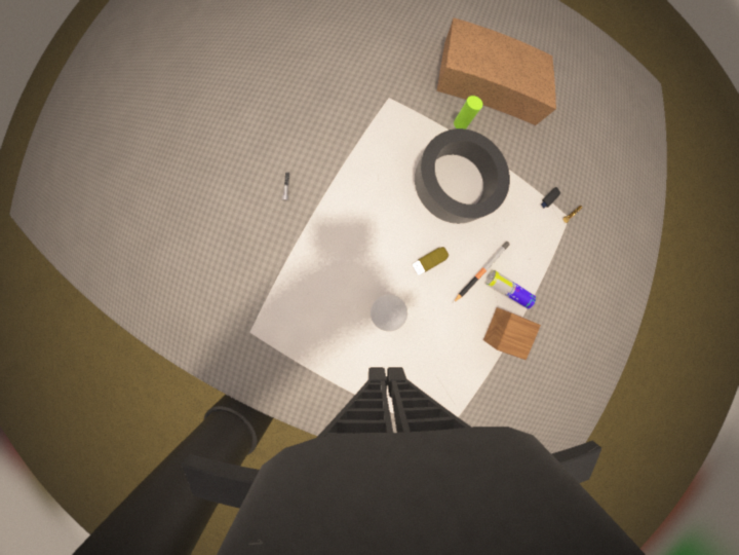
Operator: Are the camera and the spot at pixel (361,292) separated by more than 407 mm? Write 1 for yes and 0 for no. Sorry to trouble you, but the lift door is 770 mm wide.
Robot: 0
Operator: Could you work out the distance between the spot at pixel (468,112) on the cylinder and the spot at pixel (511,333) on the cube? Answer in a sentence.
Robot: Measured in 3D, the distance from the spot at pixel (468,112) on the cylinder to the spot at pixel (511,333) on the cube is 265 mm.
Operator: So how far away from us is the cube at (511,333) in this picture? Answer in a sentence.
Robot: The distance between the lens and the cube at (511,333) is 303 mm.
